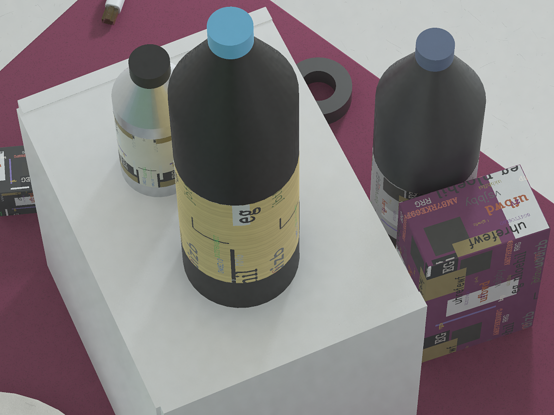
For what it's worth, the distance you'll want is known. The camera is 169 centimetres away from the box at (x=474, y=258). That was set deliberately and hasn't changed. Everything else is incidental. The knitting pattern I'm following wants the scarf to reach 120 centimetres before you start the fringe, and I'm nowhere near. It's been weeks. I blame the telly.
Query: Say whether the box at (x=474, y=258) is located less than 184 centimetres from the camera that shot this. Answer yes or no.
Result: yes
